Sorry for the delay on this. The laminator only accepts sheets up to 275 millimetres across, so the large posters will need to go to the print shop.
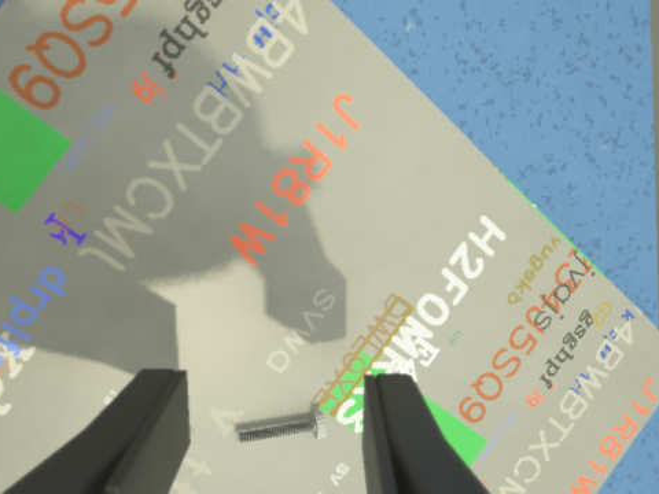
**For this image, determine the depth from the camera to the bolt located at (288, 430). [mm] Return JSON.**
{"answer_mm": 140}

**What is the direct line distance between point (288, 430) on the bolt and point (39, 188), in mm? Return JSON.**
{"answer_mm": 87}

